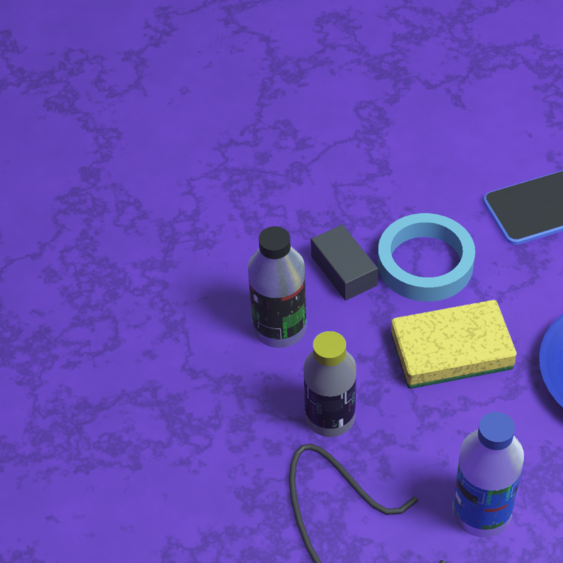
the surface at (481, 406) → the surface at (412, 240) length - 8.7 in
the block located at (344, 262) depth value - 53.3 in
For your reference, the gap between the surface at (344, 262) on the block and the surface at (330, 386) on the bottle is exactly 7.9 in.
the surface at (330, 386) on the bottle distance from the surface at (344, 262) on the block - 7.9 in
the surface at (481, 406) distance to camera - 50.2 in
